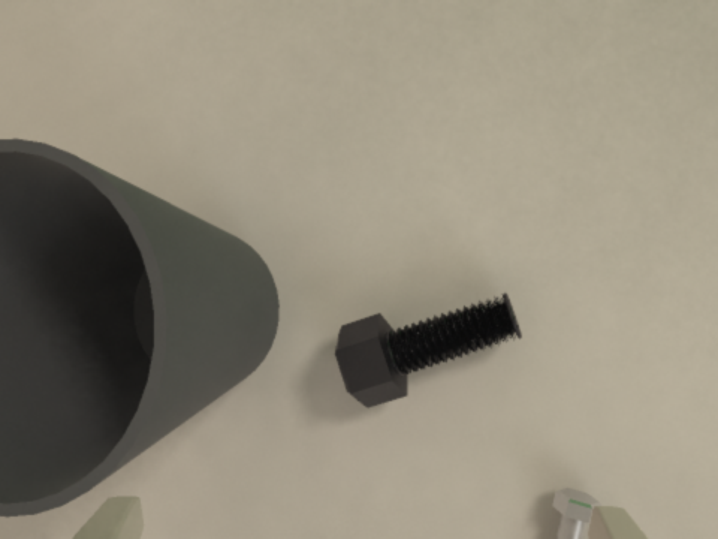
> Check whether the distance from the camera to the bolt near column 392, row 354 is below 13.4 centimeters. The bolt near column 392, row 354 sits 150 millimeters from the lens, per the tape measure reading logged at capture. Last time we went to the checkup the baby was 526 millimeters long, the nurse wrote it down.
No.
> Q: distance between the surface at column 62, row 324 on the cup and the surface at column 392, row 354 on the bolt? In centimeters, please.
8.4 centimeters
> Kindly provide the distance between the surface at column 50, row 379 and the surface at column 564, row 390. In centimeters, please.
It comes to 12.5 centimeters.
